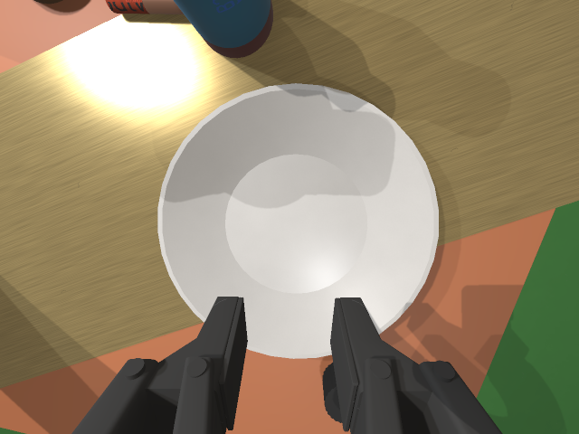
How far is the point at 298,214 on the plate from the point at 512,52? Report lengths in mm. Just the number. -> 168
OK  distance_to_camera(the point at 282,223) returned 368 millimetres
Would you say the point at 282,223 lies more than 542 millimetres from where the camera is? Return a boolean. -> False
